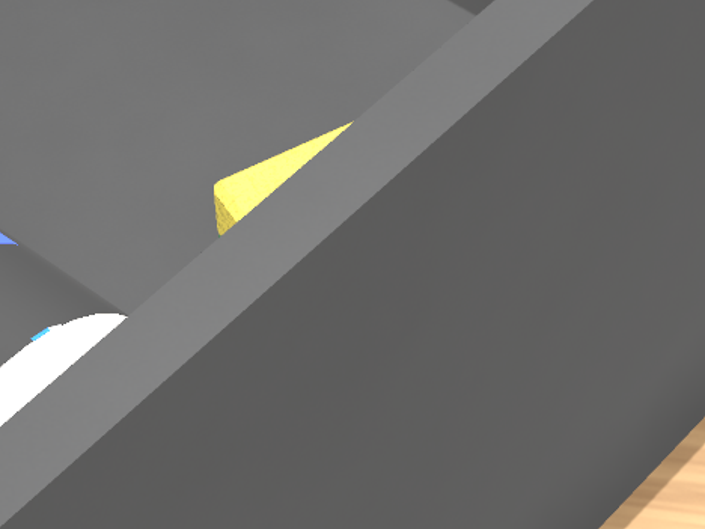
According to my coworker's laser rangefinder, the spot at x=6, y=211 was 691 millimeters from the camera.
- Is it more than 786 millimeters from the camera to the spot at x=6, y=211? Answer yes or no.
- no
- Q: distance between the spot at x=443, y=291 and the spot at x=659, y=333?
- 117 millimeters
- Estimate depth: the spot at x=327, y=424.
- 475 millimeters
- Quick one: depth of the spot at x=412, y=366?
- 491 millimeters
